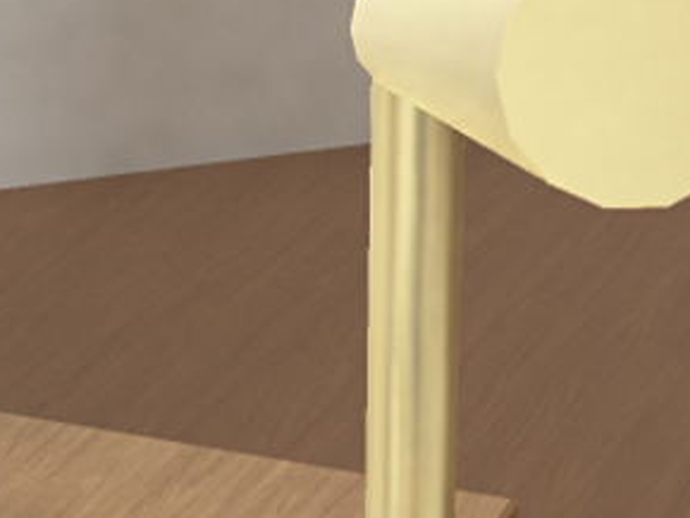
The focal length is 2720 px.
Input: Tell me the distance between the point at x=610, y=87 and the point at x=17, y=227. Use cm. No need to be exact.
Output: approx. 298 cm
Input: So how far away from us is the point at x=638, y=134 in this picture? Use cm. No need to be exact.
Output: approx. 12 cm
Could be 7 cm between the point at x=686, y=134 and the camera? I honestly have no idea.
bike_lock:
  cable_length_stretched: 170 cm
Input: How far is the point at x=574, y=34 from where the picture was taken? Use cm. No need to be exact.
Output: approx. 12 cm
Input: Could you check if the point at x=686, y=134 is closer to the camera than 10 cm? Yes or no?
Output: no
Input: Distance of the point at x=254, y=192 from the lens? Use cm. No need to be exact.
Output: approx. 320 cm
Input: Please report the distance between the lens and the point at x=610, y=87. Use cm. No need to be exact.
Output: approx. 12 cm
